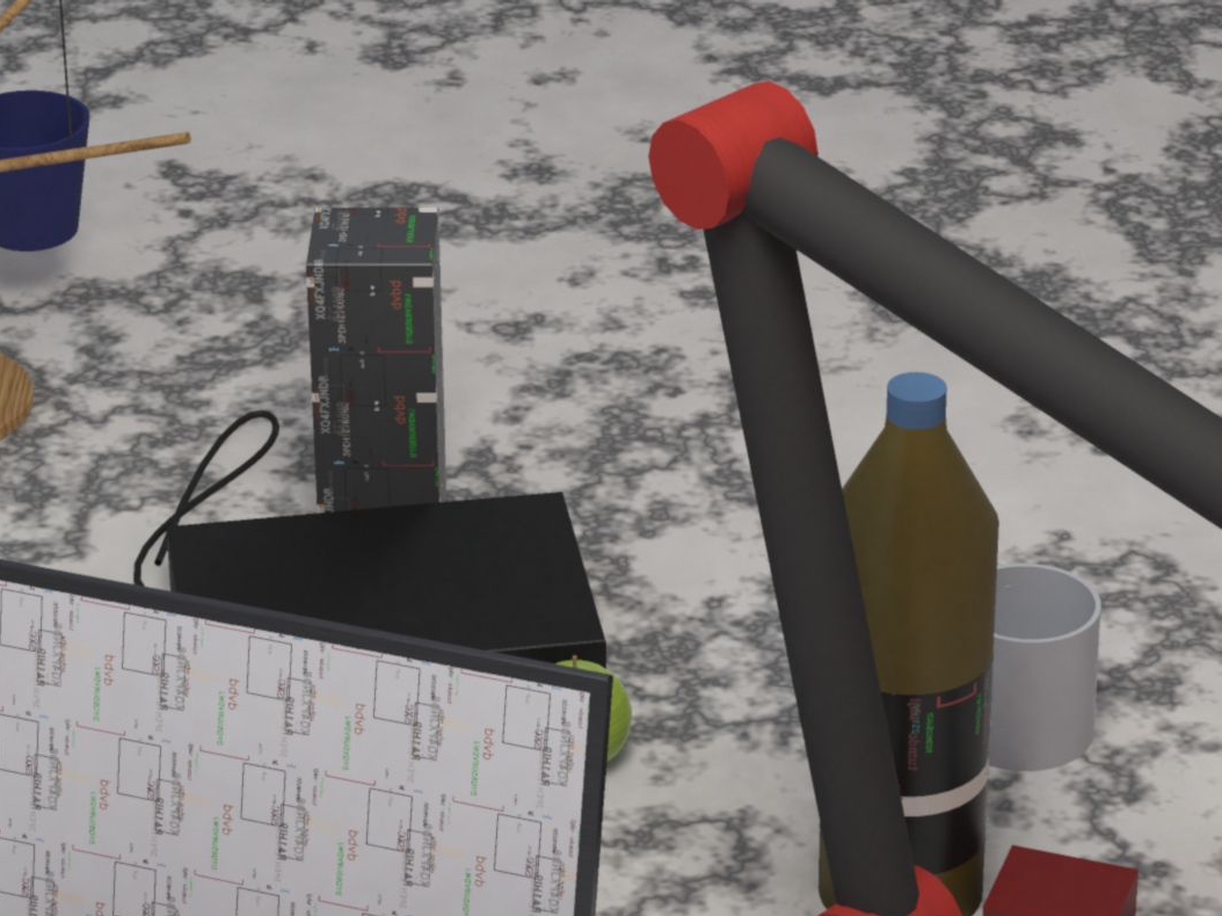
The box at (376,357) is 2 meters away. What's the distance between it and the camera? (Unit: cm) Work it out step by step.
Distance from the camera = 200.0 cm, as given
Answer: 200.0 cm
